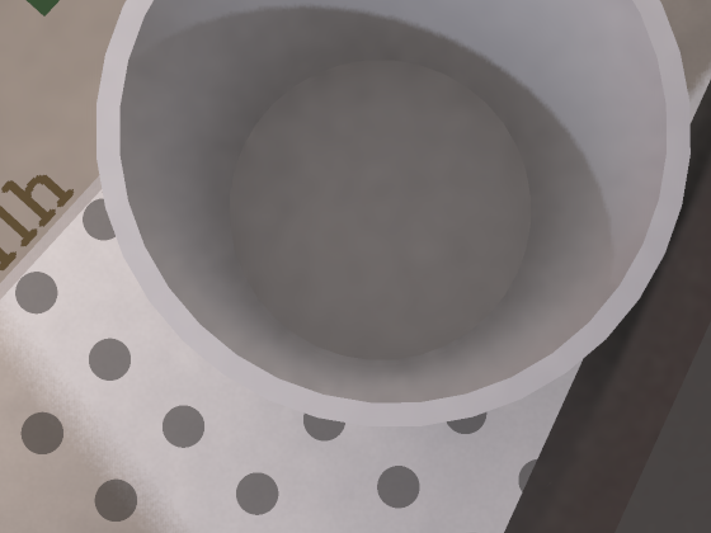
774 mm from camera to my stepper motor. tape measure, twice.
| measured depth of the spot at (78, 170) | 1191 mm |
